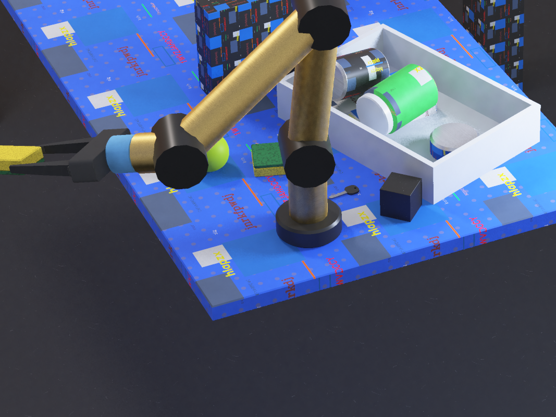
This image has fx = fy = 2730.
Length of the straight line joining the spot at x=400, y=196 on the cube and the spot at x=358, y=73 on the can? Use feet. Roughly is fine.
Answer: 1
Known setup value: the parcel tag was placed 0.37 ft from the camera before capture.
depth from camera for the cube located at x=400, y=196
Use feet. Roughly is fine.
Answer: 15
